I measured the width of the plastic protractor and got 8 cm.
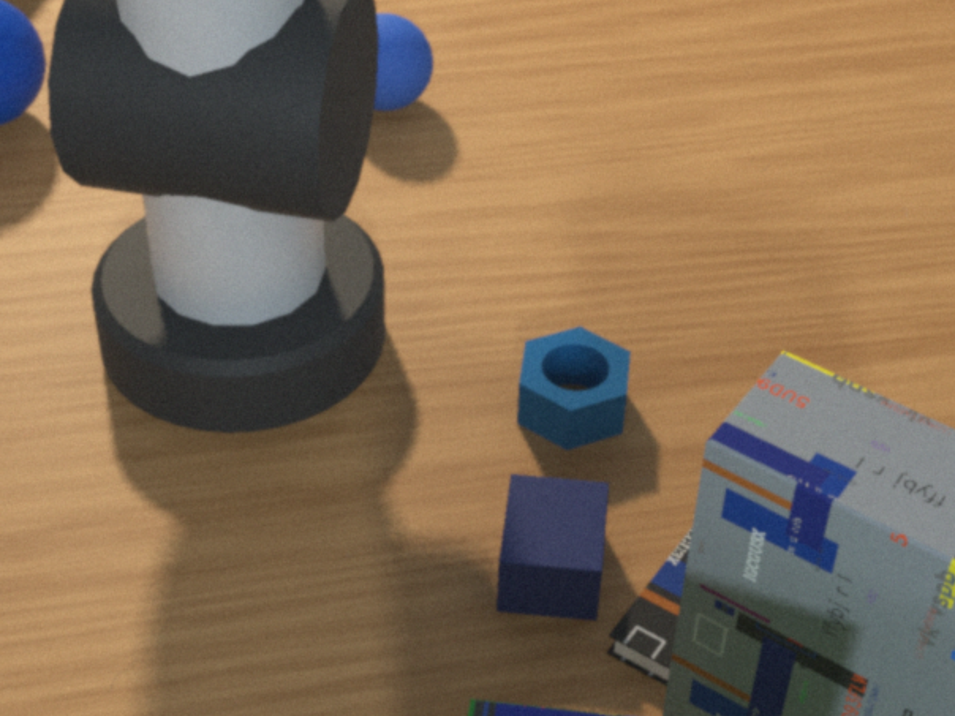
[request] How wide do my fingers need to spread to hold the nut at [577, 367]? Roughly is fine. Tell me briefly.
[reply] Maybe 4 cm.
